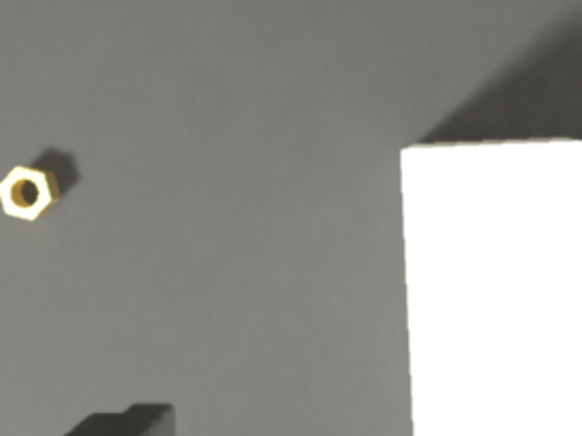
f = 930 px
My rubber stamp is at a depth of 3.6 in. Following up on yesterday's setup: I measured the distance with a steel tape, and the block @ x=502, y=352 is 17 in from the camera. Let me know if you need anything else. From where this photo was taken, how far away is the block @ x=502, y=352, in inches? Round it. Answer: That's 17 in.
